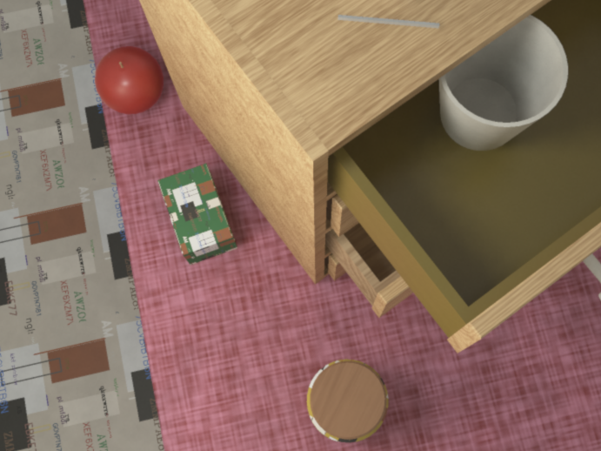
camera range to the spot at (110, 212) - 172 cm
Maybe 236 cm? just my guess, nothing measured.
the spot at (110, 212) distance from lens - 172 cm
